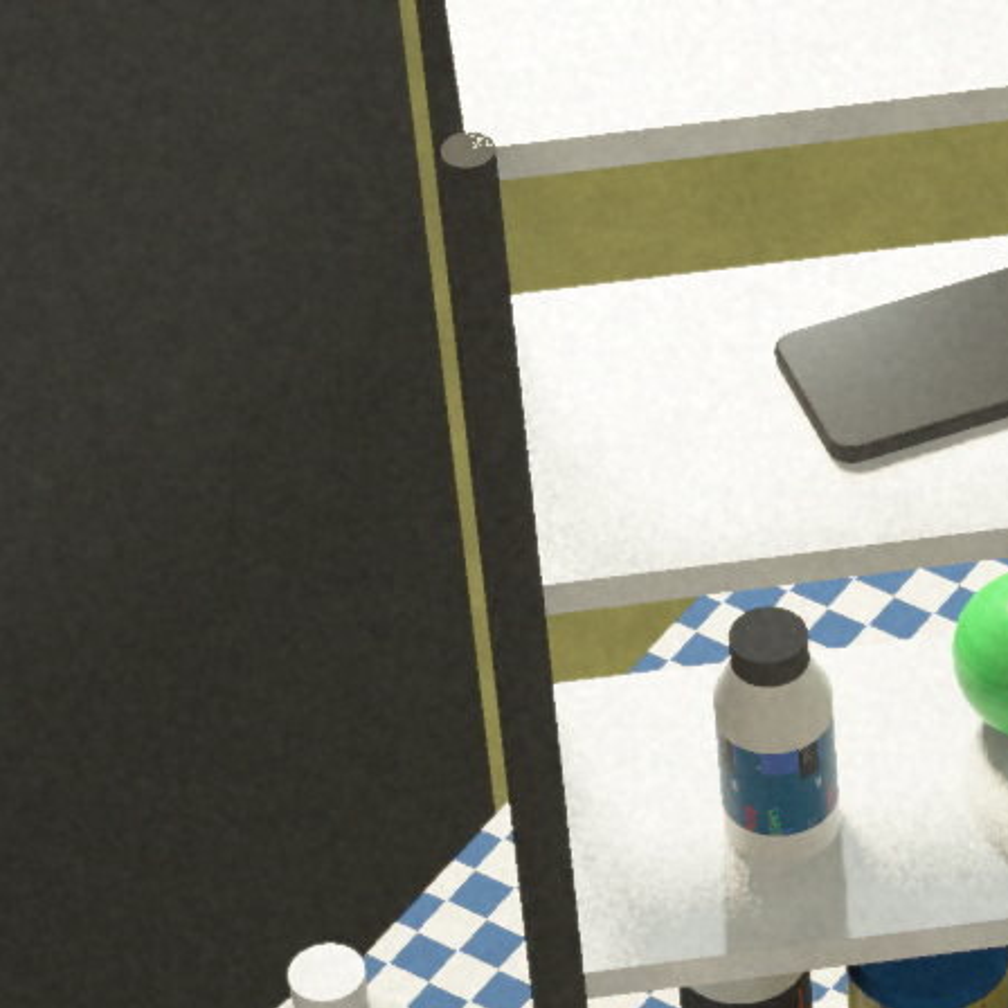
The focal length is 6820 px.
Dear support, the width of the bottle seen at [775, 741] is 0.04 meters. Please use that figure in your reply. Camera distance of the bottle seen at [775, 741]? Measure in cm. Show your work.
Physical size ≈ 4.0 cm (your figure)
Opposite edges: (716, 739), (832, 730)
Size in the image = √((832 − 716)² + (739 − 730)²) = 116 px
Depth = focal length × physical size / size in the image = 6820 × 4.0 / 116 = 235.2 cm
